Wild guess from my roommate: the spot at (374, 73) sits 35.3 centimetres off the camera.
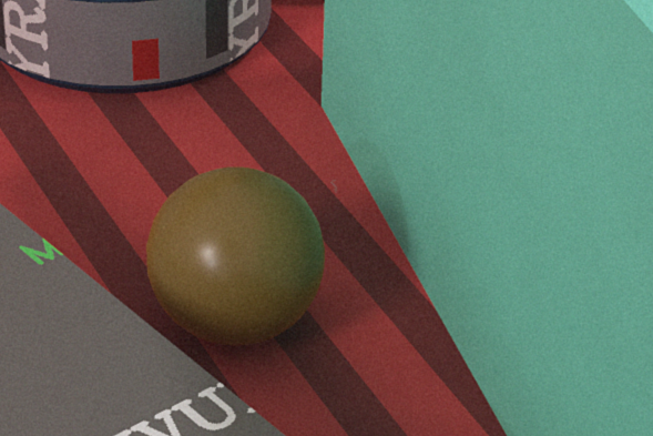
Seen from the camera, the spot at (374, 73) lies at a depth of 47.5 centimetres.
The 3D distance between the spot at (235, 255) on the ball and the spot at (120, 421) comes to 5.5 centimetres.
